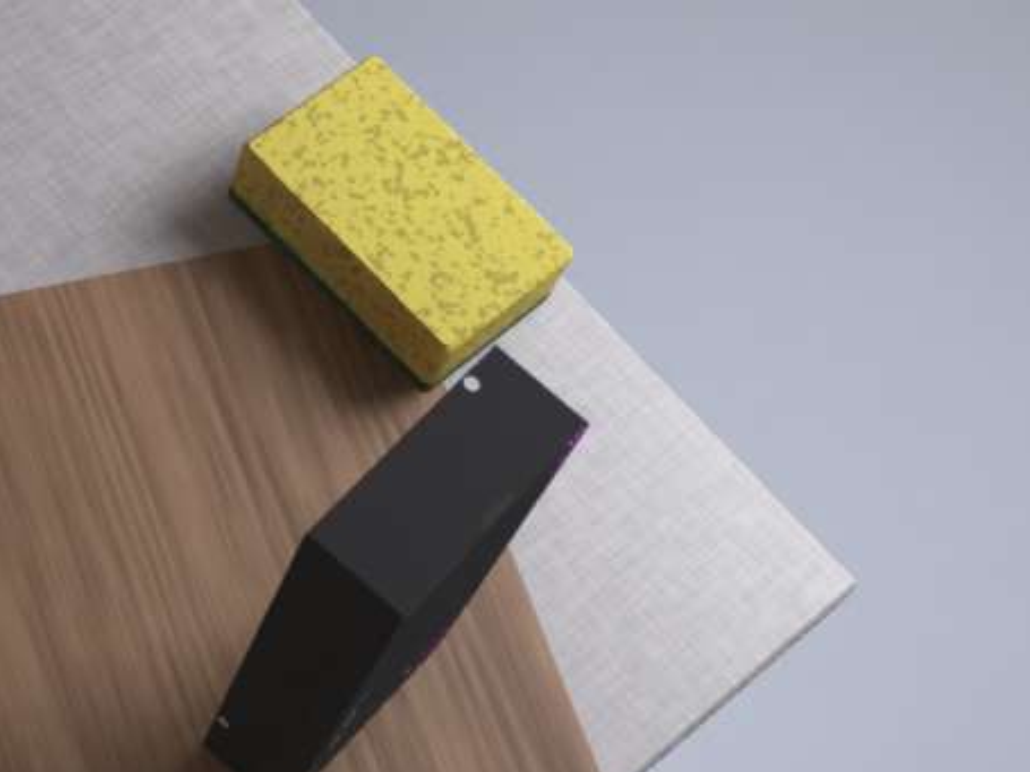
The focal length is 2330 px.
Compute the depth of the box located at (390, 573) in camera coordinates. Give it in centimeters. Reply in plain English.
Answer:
It's 66.7 cm away.
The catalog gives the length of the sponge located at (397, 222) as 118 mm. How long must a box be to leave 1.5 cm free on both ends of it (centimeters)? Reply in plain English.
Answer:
It works out to 14.8 cm.
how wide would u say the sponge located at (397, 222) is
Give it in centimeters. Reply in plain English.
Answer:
8 cm
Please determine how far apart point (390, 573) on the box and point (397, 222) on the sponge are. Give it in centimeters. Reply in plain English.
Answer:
25.9 cm
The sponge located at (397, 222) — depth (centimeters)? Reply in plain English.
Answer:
The camera is 88.4 cm from the sponge located at (397, 222).
